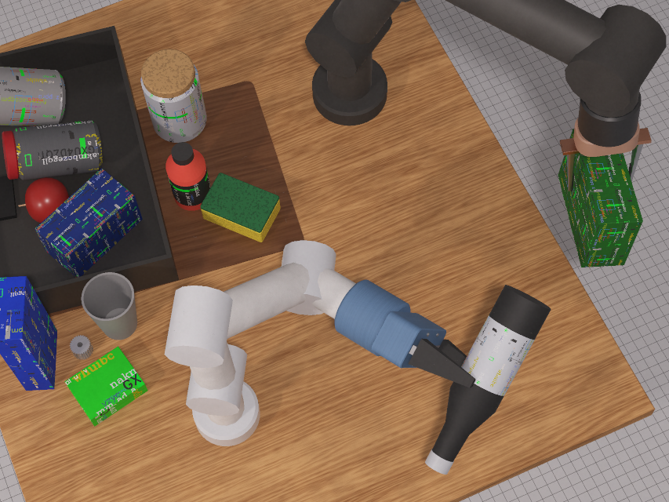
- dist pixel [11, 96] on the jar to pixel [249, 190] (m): 0.36
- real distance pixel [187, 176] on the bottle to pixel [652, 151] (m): 1.28
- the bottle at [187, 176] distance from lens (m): 1.78
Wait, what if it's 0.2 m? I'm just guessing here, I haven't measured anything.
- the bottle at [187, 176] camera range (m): 1.78
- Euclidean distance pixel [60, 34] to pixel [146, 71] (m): 0.27
